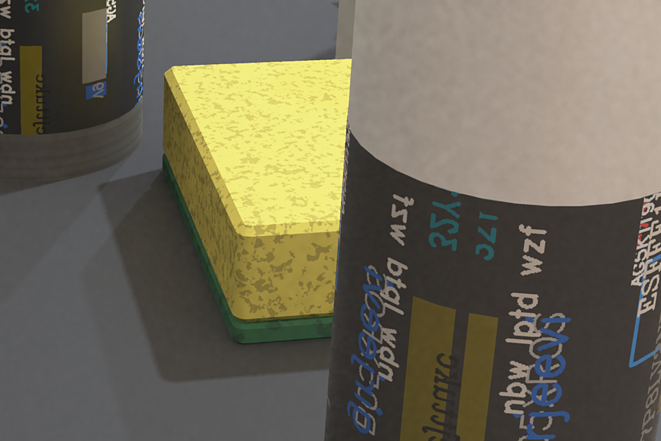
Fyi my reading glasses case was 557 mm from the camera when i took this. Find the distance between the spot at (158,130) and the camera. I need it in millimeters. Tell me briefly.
Close to 584 mm.
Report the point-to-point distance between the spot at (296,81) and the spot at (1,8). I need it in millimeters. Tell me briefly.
Somewhere around 86 mm.
